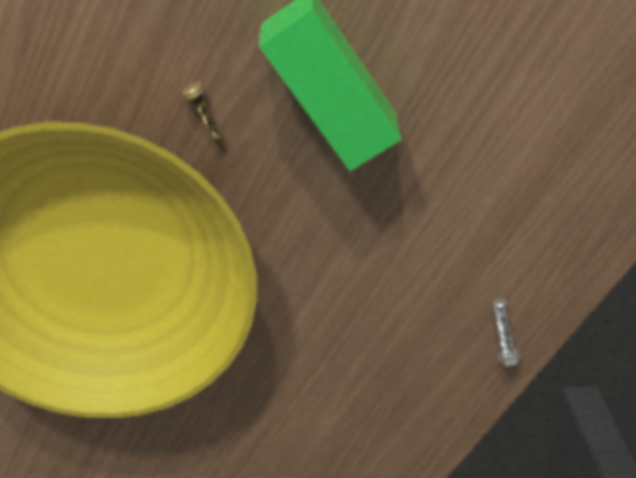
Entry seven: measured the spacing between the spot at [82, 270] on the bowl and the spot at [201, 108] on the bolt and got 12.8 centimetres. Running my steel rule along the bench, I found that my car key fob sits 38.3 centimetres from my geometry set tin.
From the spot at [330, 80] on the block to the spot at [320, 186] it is 8.3 centimetres.
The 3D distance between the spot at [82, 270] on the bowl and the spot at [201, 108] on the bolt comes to 12.8 centimetres.
